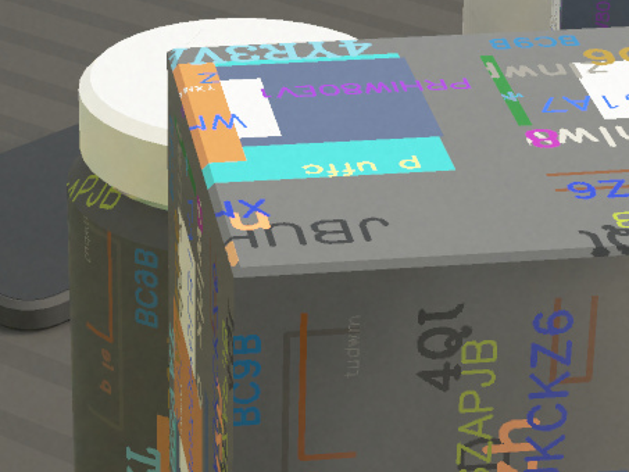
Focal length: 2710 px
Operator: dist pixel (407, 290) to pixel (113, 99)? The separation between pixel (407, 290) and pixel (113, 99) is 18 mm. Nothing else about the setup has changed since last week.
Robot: About 17.8 cm, going by the photo. Is 18 mm a typo?
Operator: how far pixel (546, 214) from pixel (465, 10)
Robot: 38.8 cm.
